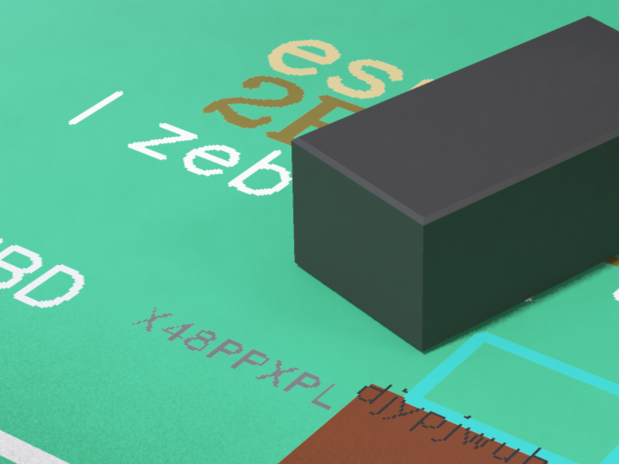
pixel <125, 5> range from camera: 0.47 meters
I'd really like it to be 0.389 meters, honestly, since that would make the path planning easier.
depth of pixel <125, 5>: 0.47 meters
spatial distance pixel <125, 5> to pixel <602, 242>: 0.131 meters
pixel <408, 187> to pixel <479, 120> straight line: 0.024 meters
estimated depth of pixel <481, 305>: 0.371 meters
